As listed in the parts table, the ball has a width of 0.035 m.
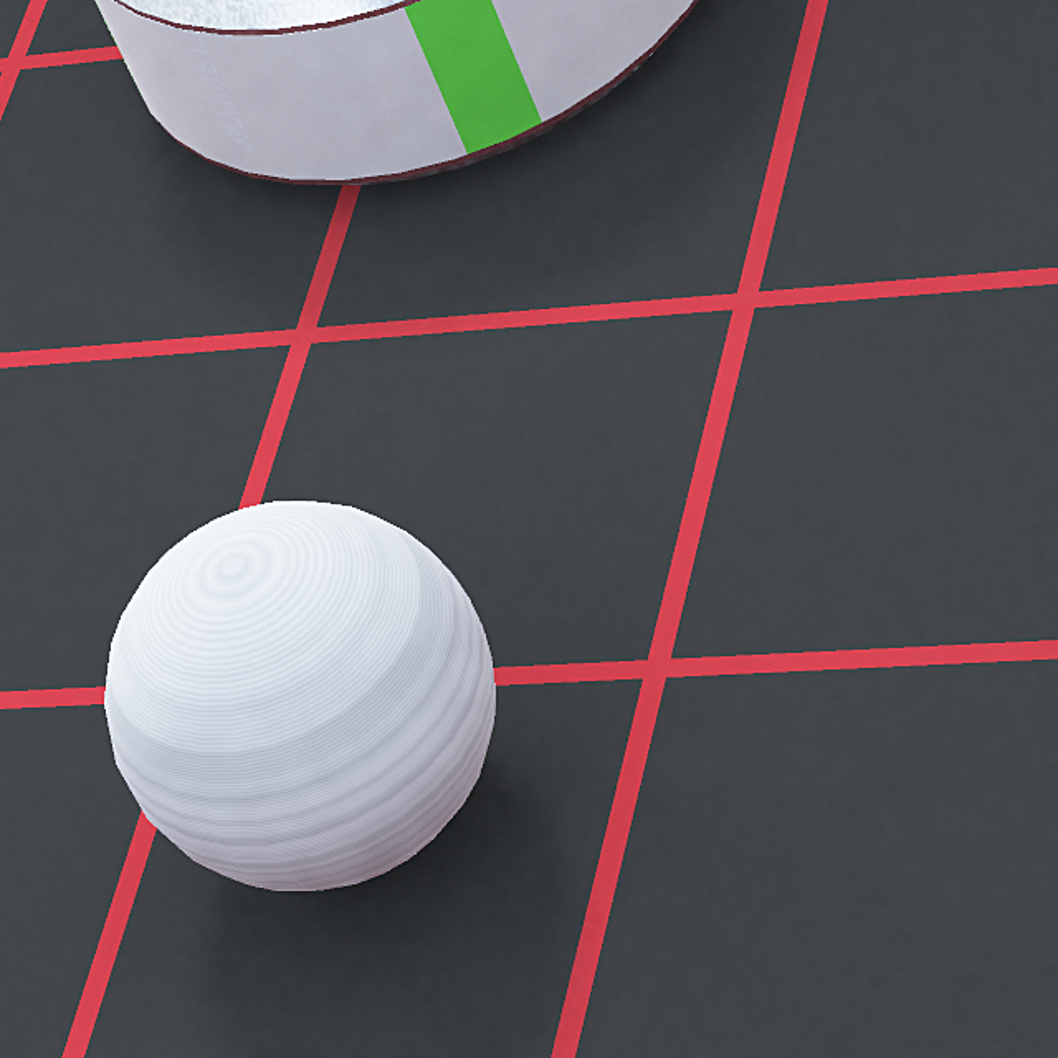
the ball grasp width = 0.035 m
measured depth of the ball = 0.426 m
